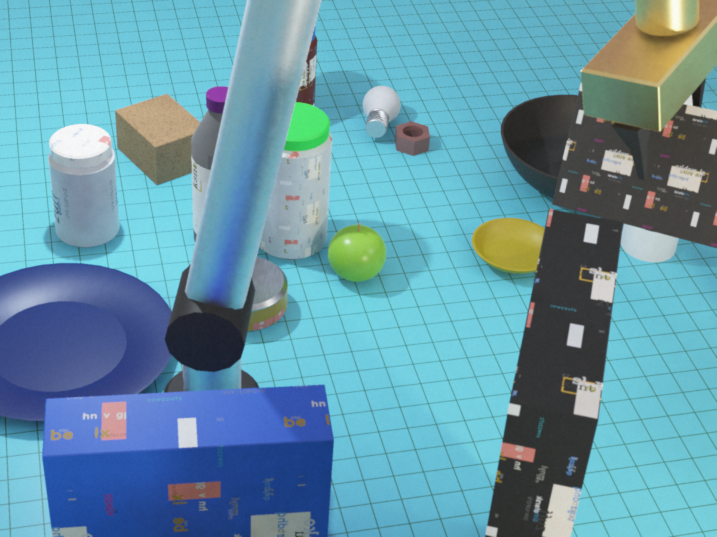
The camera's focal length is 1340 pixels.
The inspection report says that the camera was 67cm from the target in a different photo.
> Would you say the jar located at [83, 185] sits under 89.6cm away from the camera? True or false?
False.
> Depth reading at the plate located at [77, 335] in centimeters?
128.9
